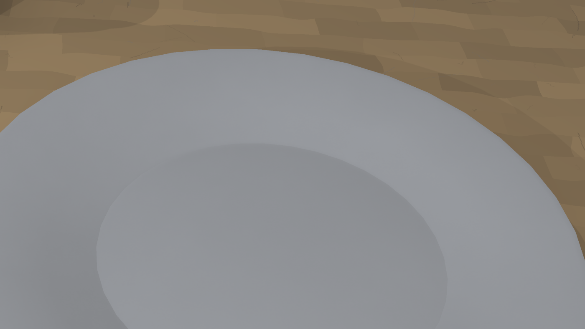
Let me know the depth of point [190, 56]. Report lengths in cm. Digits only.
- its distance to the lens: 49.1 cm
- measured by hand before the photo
49.1
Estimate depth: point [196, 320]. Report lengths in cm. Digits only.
38.3
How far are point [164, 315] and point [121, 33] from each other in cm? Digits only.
20.6
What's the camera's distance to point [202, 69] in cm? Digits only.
48.9
